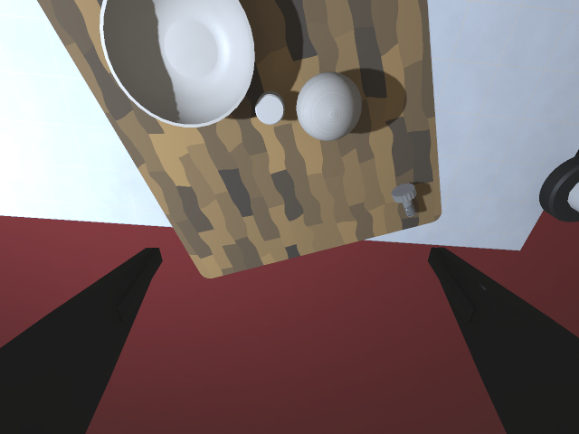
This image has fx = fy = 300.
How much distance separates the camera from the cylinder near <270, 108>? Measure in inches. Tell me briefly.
It's roughly 12.6 inches from the lens.
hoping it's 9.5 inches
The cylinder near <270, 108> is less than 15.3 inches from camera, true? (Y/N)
Y
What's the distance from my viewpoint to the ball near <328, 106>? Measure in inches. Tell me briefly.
Approximately 11.1 inches.
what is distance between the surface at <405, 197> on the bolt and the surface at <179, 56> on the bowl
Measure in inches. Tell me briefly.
Roughly 11.7 inches in a straight line.
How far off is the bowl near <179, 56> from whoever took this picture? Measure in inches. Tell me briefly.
I'd estimate 12.4 inches.
